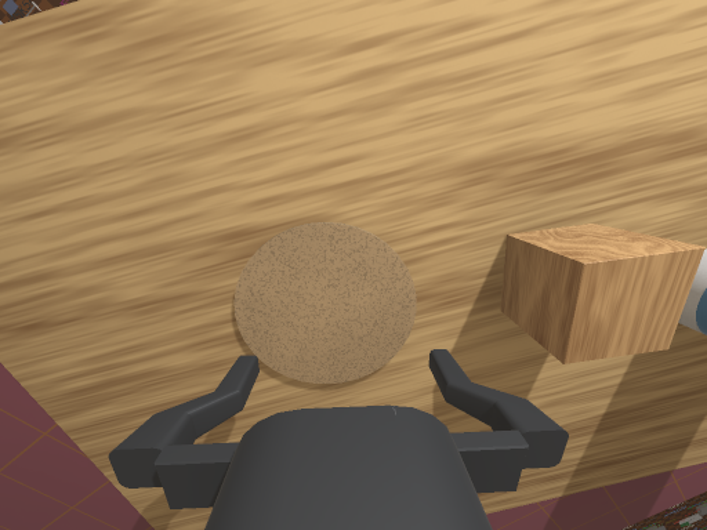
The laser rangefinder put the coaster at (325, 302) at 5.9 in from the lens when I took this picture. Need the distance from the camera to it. 5.9 in
